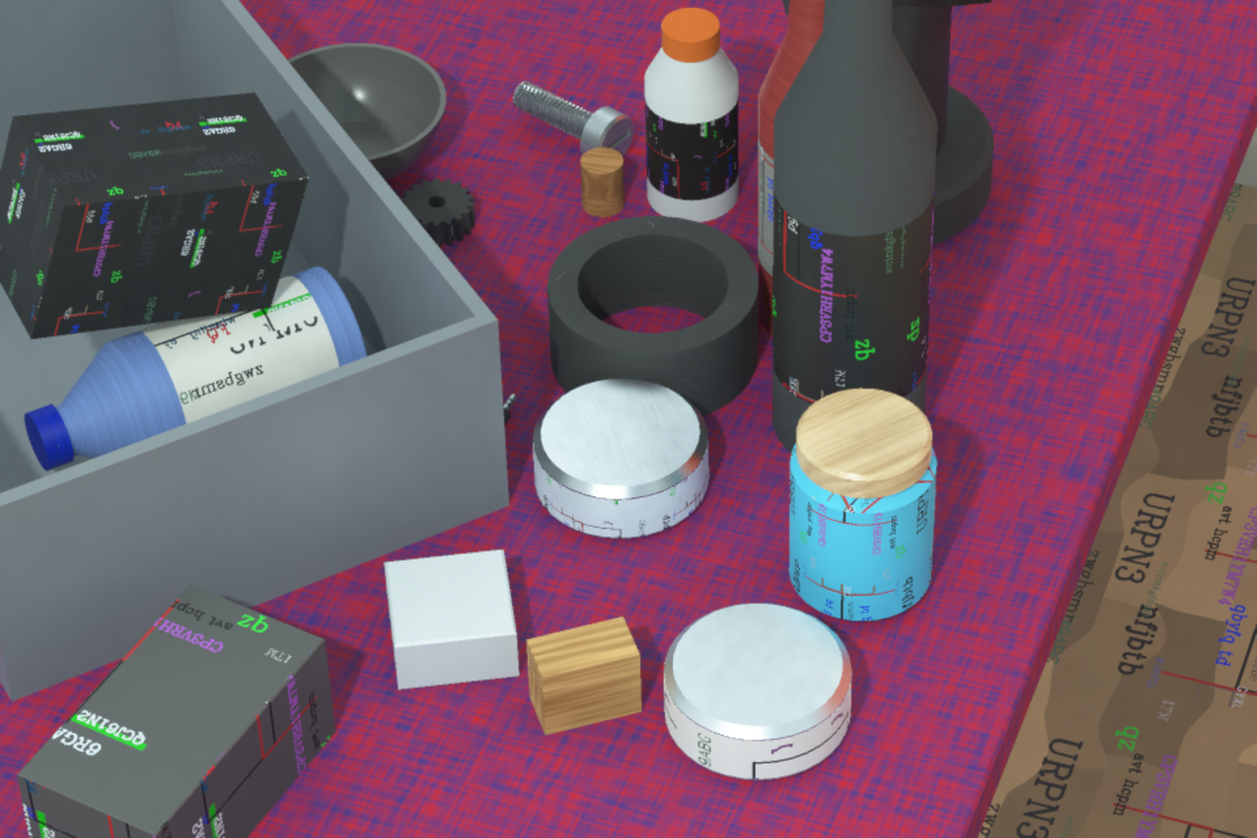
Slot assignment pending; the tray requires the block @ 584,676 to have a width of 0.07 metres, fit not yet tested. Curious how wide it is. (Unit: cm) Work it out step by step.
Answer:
Depth ≈ 167.9 cm
Opposite edges: (529, 689), (639, 662)
Size in pixels = √((639 - 529)² + (689 - 662)²) = 113 px
Focal length ≈ 3700 px
Real size = depth × size in pixels / focal length = 167.9 × 113 / 3700 = 5.1 cm
